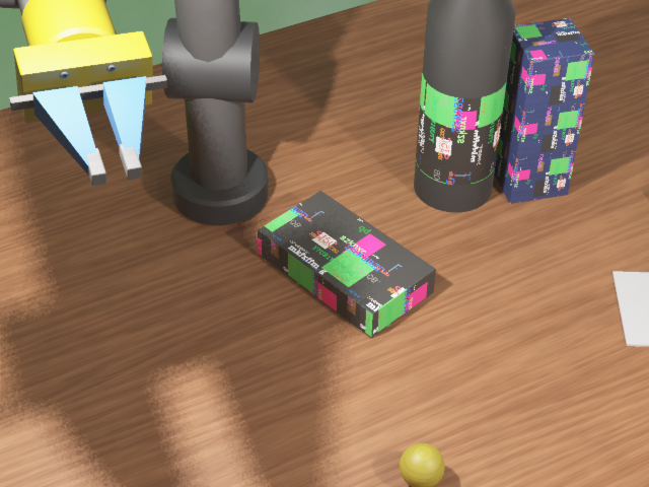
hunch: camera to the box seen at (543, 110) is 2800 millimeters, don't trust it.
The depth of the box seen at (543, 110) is 1289 millimeters.
